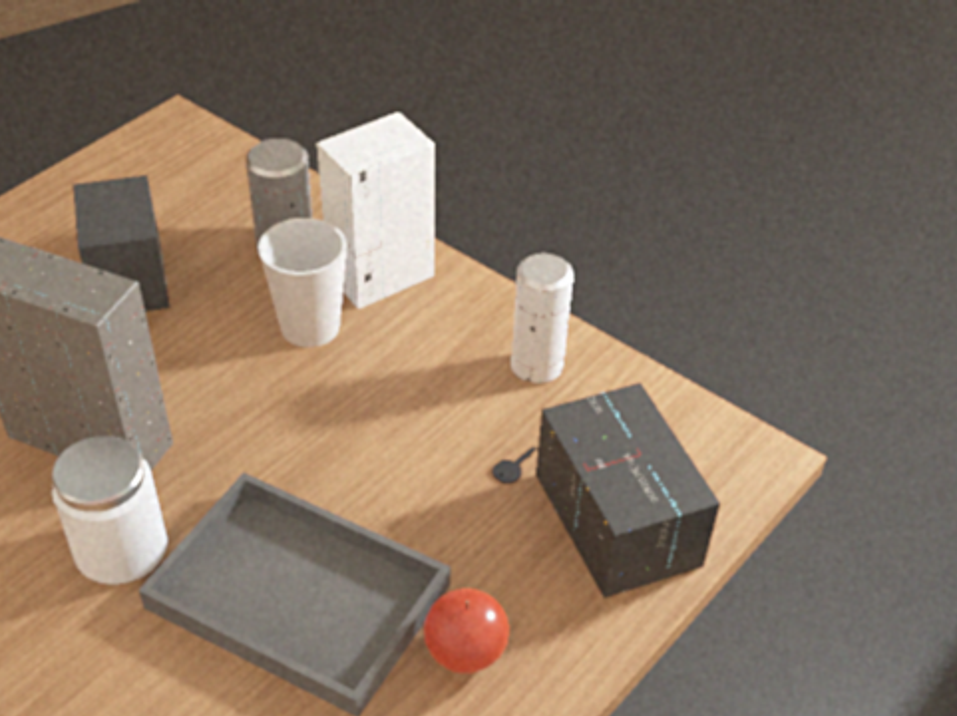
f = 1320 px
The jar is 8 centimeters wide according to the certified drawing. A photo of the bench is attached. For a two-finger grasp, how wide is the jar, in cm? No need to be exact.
8 centimeters
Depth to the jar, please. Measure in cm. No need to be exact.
Around 110 centimeters
